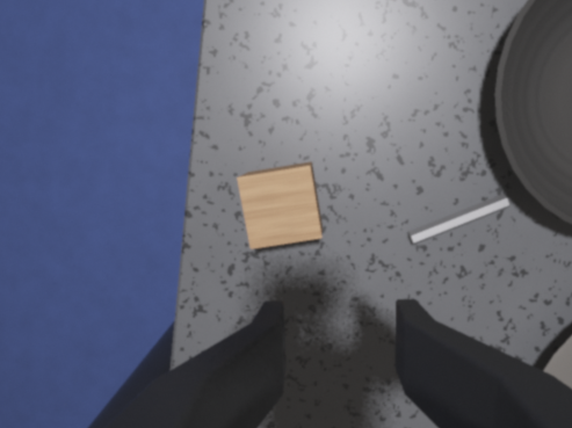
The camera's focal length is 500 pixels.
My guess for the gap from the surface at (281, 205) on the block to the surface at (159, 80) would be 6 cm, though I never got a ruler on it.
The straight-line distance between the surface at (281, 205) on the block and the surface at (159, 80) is 99 cm.
